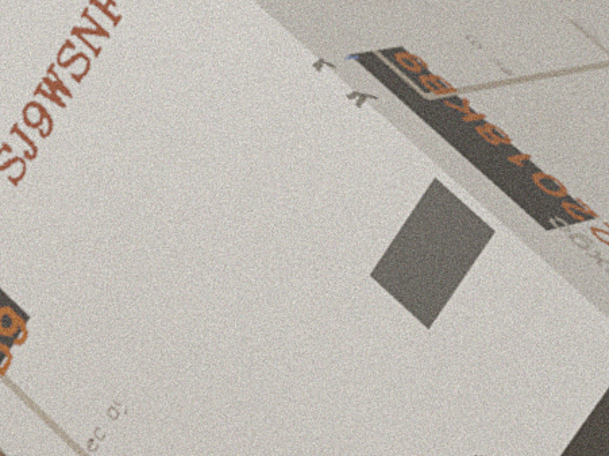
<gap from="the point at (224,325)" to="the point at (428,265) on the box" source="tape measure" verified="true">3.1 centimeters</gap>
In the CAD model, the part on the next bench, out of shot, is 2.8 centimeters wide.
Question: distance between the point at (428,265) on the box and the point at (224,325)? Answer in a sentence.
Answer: Between the point at (428,265) on the box and the point at (224,325), the distance is 3.1 centimeters.

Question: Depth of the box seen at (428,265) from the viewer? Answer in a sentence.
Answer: The depth of the box seen at (428,265) is 49 centimeters.

